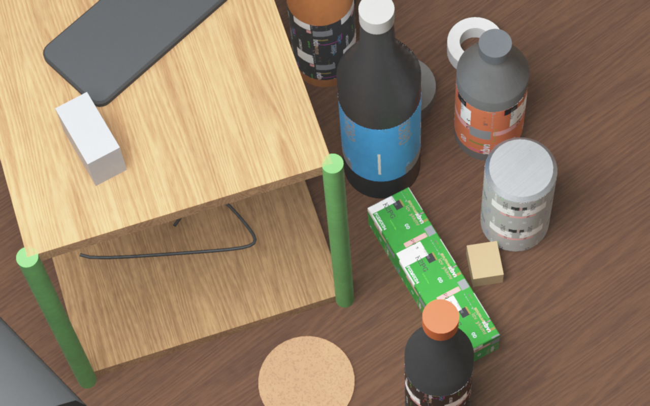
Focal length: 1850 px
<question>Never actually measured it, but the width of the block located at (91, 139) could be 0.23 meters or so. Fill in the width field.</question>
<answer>Close to 0.03 meters.</answer>
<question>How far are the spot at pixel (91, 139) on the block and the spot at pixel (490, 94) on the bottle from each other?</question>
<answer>Roughly 0.42 meters in a straight line.</answer>
